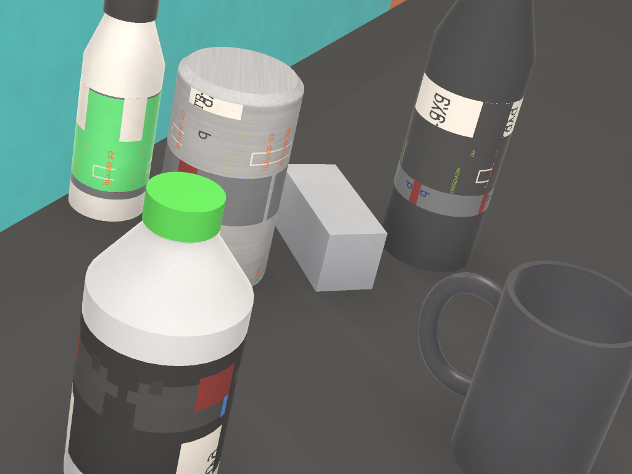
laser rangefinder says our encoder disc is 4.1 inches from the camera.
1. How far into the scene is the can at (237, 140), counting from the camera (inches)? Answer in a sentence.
In camera coordinates, the can at (237, 140) has a depth of 21.8 inches.
